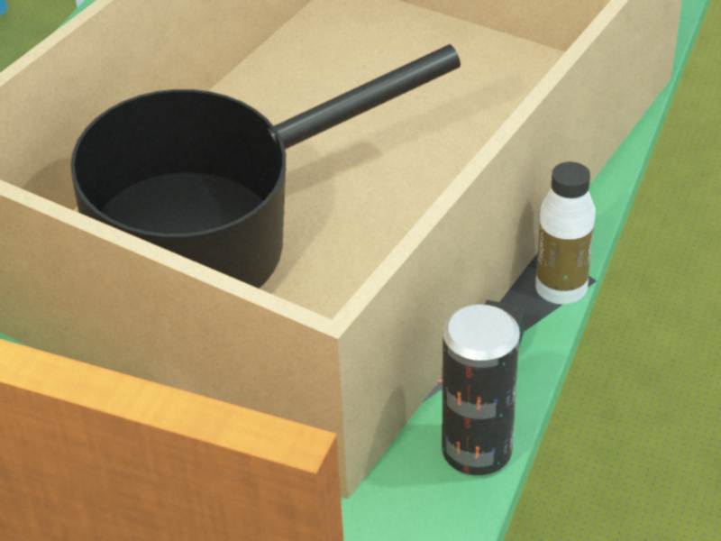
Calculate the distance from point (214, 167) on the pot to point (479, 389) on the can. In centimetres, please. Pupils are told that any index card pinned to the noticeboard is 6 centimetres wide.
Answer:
around 37.3 cm
